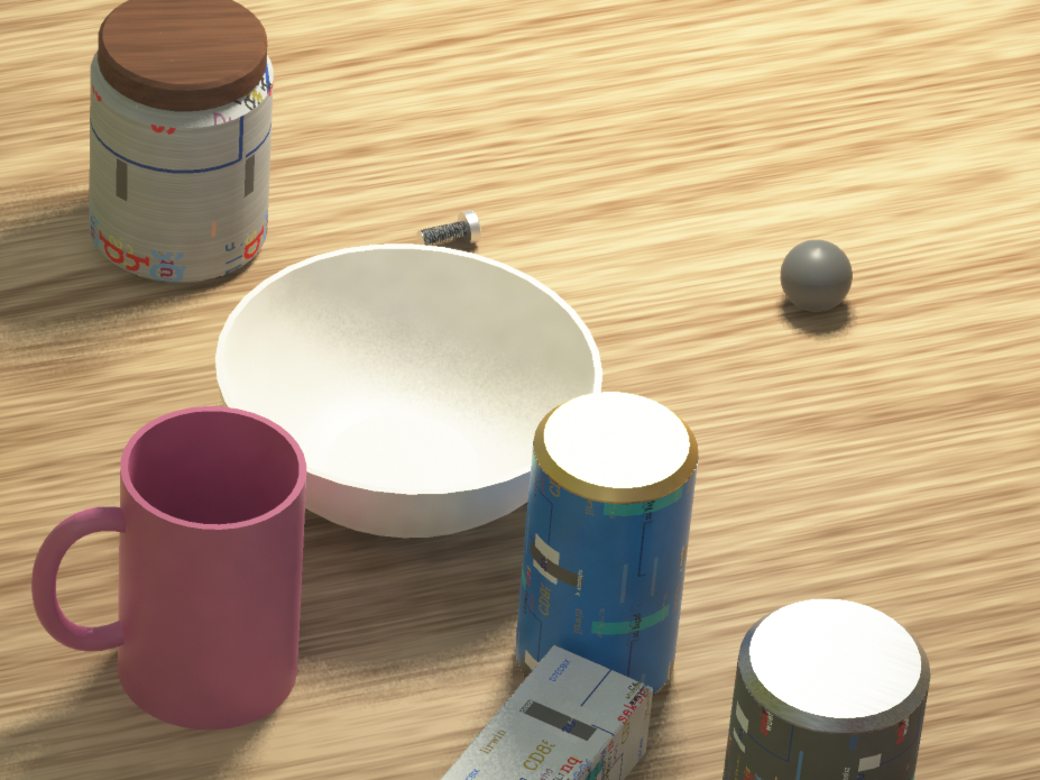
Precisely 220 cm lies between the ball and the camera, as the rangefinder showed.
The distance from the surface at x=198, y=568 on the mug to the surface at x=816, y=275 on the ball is 39 cm.
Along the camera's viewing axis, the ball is 220 cm out.
